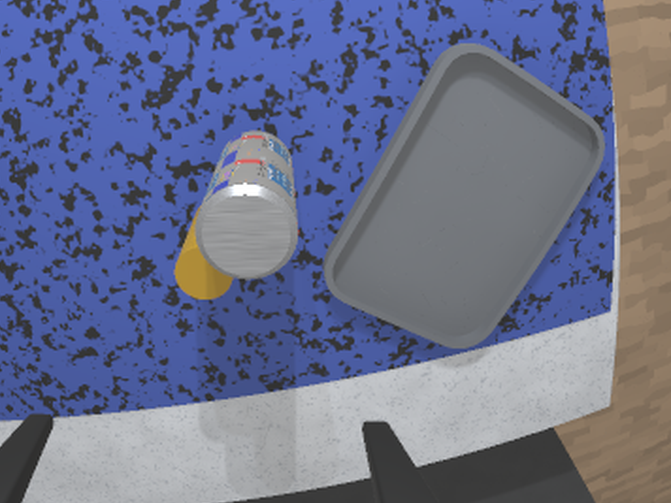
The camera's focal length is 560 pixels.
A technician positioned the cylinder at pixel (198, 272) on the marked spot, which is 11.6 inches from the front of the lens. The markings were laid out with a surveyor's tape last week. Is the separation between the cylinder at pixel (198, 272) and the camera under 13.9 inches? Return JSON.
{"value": true}

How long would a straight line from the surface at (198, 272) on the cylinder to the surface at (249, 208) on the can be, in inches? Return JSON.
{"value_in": 2.8}

